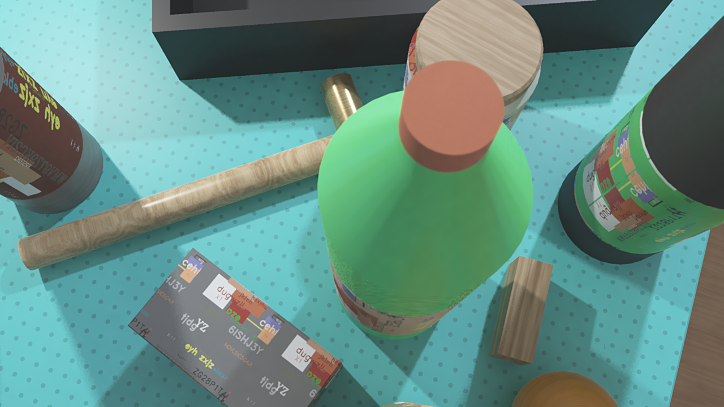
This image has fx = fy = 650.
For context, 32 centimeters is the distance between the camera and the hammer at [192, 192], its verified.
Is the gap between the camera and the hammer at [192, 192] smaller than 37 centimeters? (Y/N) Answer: Y
